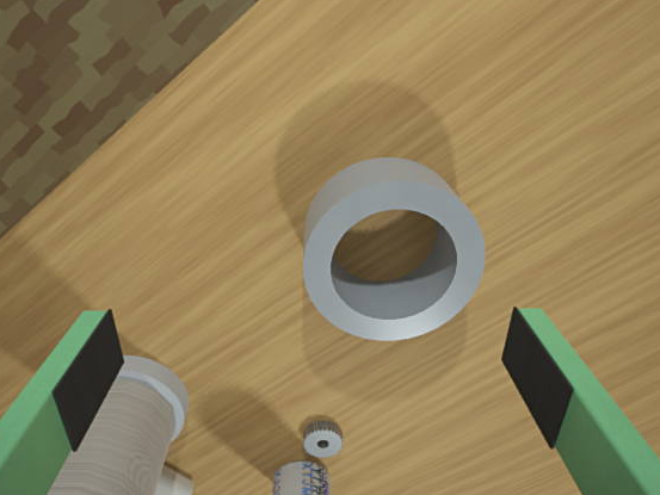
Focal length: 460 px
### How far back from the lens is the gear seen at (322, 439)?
15.5 inches

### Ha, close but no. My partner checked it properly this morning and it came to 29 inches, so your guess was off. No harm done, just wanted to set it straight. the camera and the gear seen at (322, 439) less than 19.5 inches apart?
Nope

